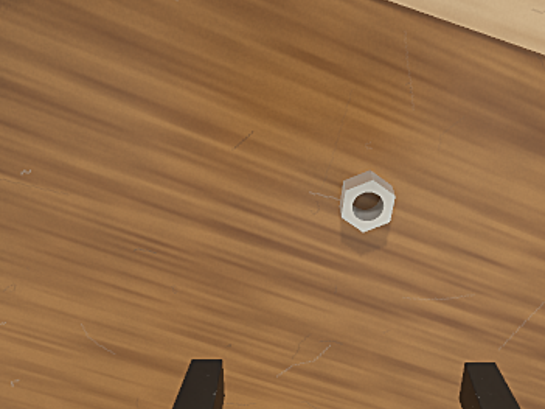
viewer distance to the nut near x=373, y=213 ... 21 cm
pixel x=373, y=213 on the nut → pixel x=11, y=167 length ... 12 cm
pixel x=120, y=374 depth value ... 24 cm
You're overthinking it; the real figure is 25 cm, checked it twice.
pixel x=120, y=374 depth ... 25 cm
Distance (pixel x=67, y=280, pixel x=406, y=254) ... 12 cm
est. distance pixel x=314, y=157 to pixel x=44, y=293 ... 11 cm
